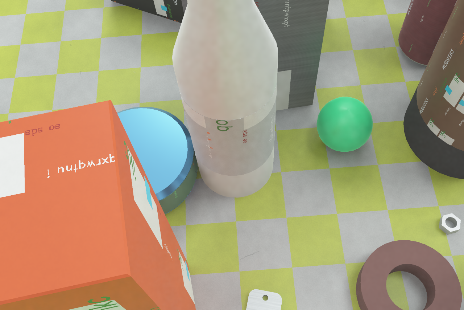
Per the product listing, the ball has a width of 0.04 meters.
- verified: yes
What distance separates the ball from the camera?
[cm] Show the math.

Physical size = 4.0 cm, as given
Edge pixels: (316, 124), (372, 124)
Apparent size = 372 - 316 = 56 px
Focal length ≈ 510 px
Depth = focal length * physical size / apparent size = 510 * 4.0 / 56 = 36.4 cm
